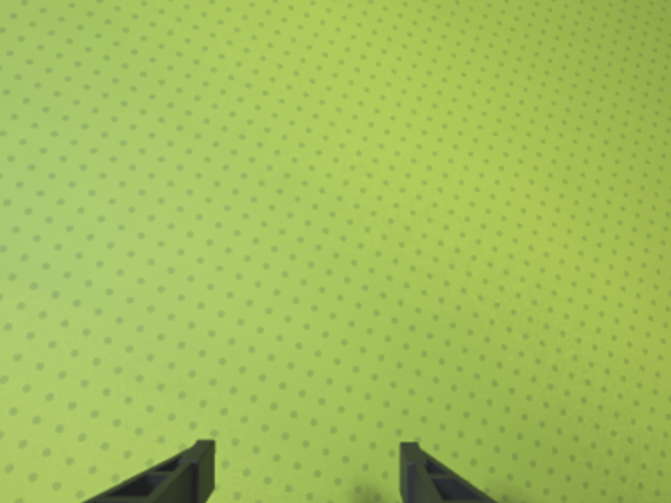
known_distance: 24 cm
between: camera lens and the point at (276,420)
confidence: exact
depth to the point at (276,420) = 24 cm
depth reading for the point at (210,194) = 27 cm
